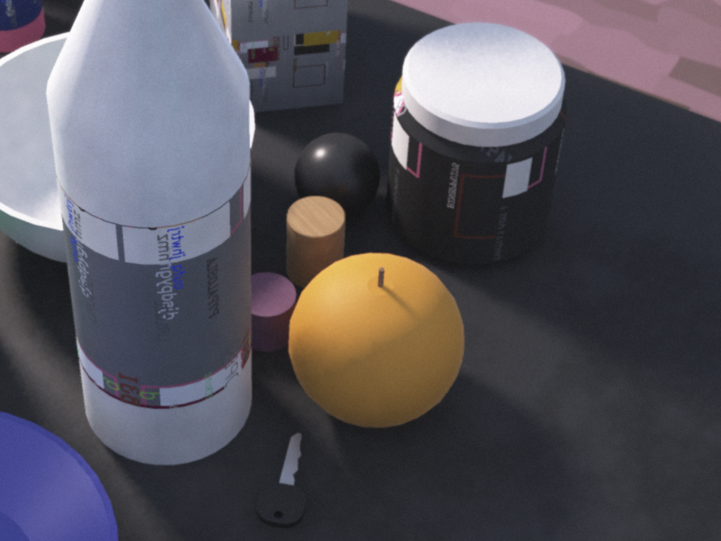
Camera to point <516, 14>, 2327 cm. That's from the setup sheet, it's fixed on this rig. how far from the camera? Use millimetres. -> It looks closer to 2327 millimetres, so I'd double-check that 2327 cm.
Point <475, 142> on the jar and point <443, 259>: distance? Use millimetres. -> 77 millimetres.
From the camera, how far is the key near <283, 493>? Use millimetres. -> 727 millimetres.
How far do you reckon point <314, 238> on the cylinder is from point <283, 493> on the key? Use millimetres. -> 127 millimetres.
